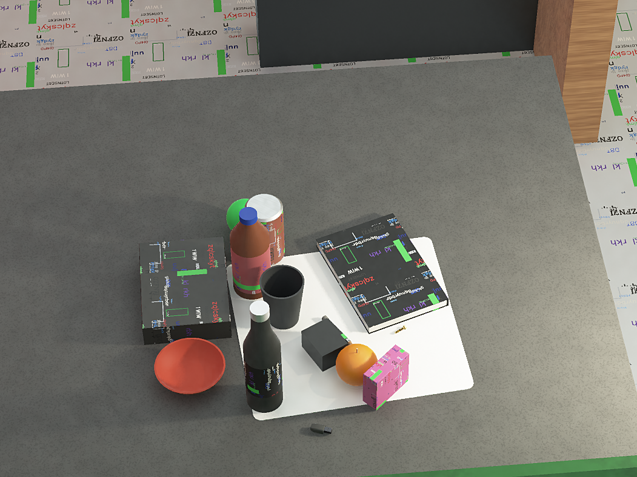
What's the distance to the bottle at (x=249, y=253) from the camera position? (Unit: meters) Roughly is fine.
3 m

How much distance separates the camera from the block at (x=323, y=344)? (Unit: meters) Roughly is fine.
2.9 m

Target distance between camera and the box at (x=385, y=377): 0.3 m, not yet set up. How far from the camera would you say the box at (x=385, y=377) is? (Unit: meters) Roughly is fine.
2.8 m

